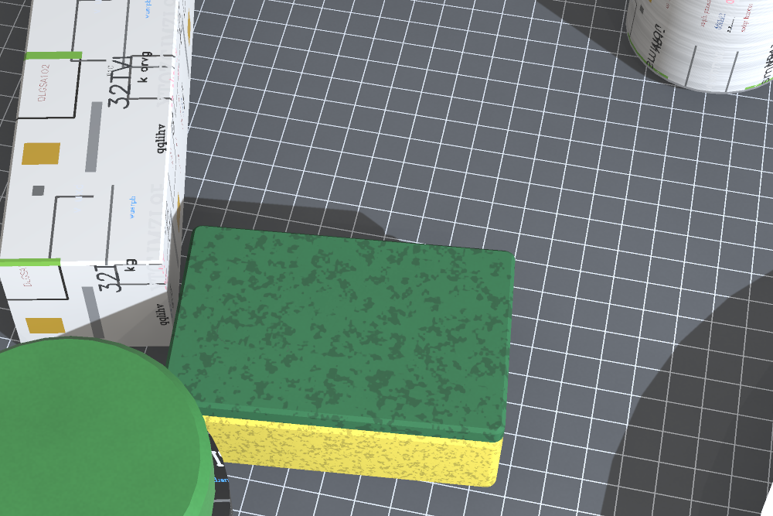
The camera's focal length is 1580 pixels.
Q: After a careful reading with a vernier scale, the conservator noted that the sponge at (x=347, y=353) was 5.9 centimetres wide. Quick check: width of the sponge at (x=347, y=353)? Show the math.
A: Real size = 5.9 cm (given)
No estimate is needed, so the answer is 5.9 cm.
